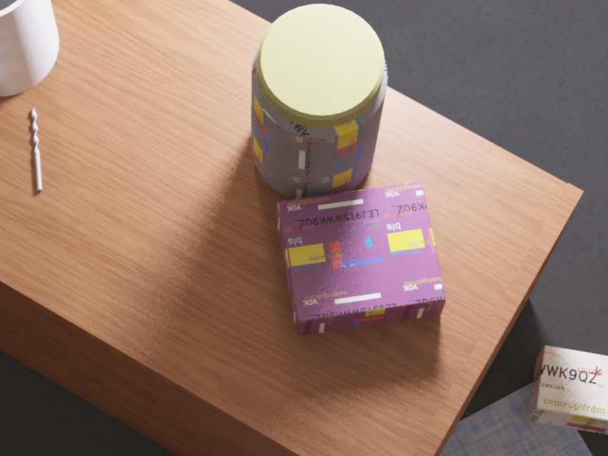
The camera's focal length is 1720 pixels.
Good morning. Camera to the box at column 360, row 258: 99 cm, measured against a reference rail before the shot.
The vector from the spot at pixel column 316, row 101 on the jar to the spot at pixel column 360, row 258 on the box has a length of 11.4 cm.
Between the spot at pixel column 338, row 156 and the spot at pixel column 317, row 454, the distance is 17 cm.
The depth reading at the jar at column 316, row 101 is 91.9 cm.
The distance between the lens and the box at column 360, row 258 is 99 cm.
